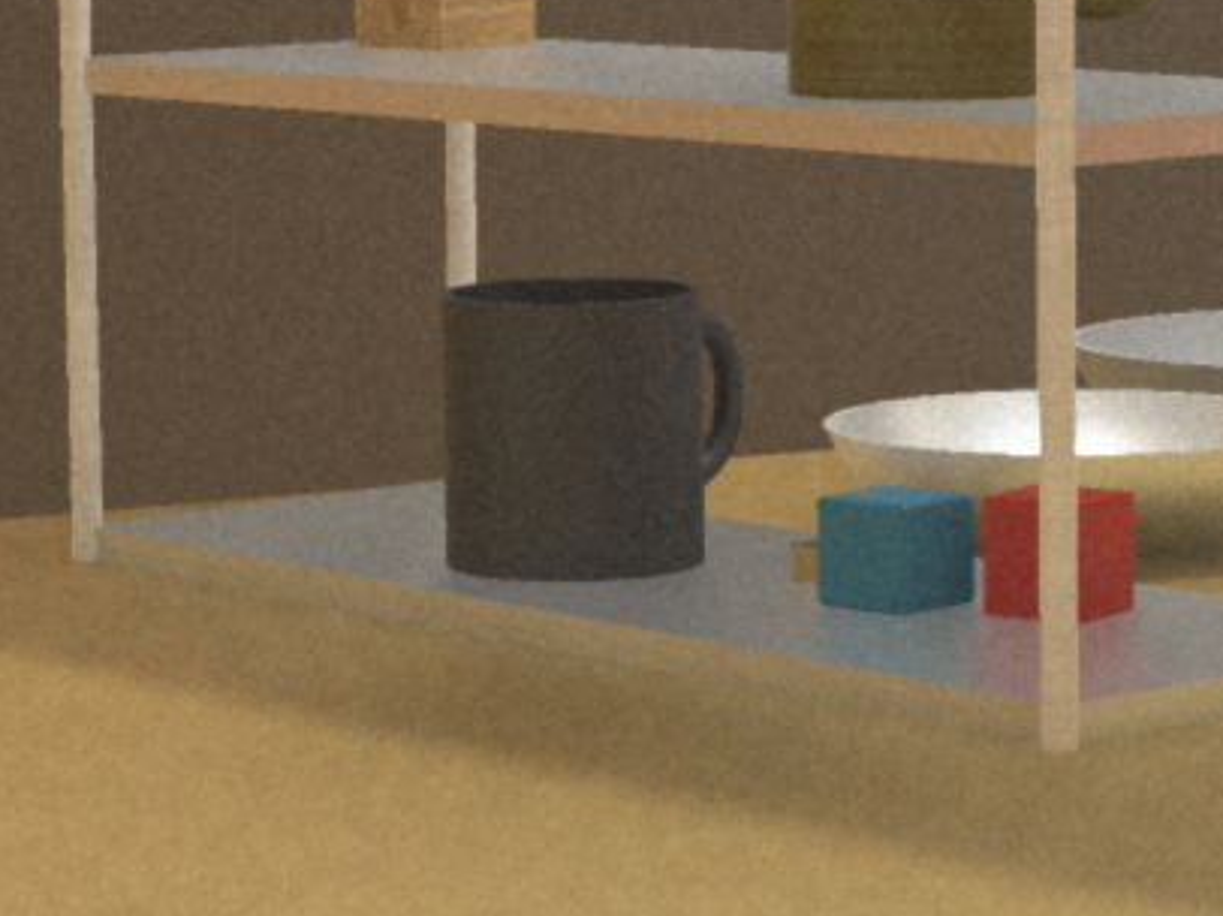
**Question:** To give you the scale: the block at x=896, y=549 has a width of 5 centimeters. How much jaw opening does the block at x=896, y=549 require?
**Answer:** The block at x=896, y=549 has a width of 5 centimeters.

